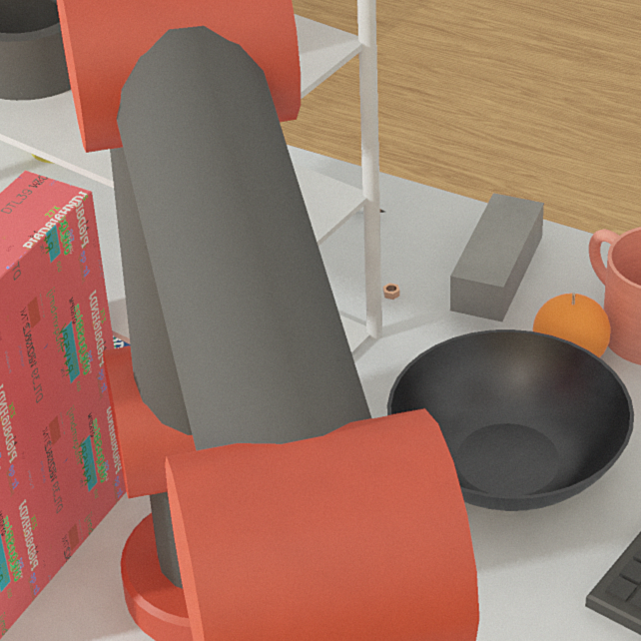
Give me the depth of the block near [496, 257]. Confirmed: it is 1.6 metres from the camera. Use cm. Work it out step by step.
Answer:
Distance = 160.0 cm (as stated)
No estimate is needed, so the answer is 160.0 cm.
